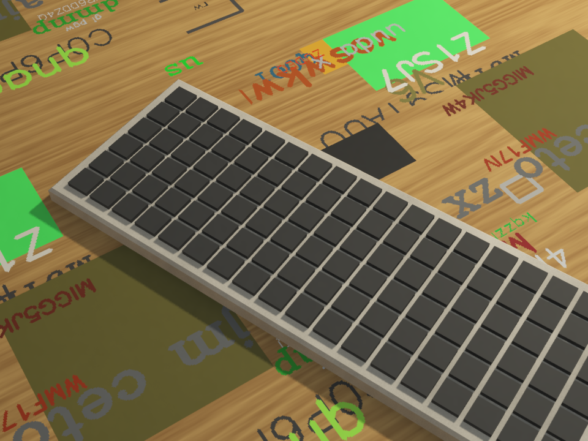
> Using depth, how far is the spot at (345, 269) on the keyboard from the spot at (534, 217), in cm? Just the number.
13.7
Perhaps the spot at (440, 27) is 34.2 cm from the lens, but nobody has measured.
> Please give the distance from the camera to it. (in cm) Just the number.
66.8
